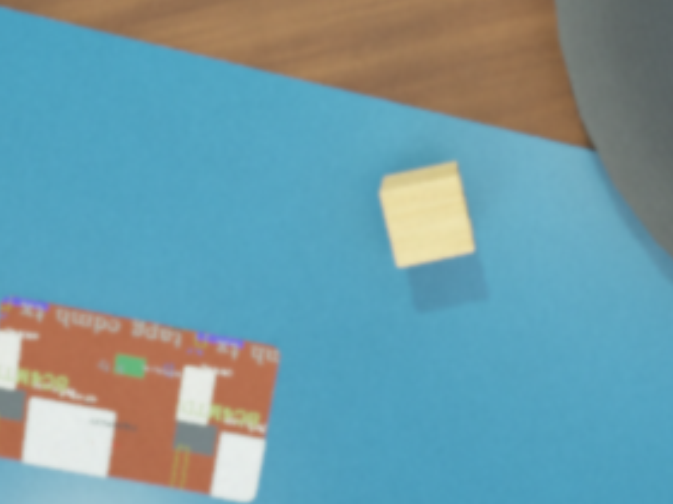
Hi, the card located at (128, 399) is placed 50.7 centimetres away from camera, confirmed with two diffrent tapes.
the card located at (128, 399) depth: 50.7 centimetres
